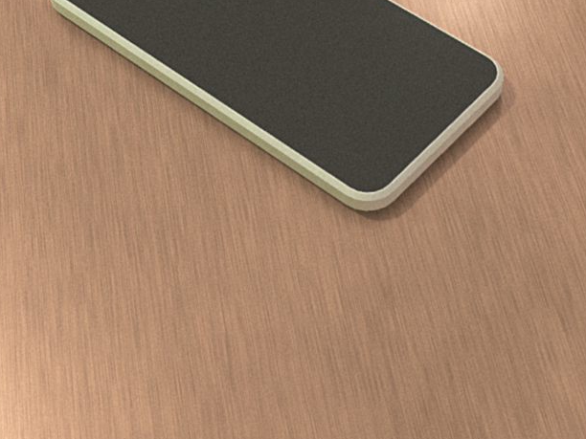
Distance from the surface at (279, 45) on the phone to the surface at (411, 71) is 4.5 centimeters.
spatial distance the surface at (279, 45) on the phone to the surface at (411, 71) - 4.5 centimeters
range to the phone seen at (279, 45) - 46.2 centimeters
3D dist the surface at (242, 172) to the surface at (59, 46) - 8.6 centimeters
